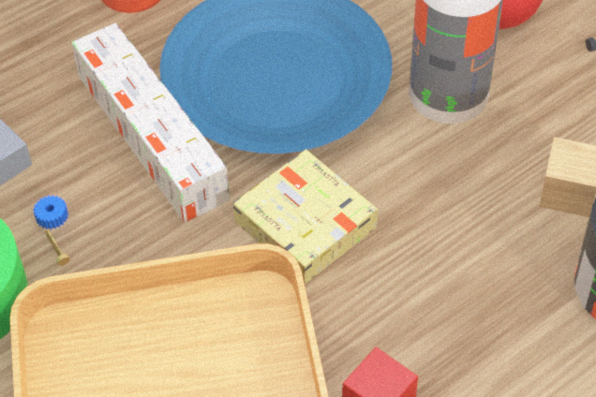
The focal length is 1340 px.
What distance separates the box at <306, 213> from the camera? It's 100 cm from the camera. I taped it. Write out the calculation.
Depth = 100.0 cm (as stated)
Answer: 100.0 cm
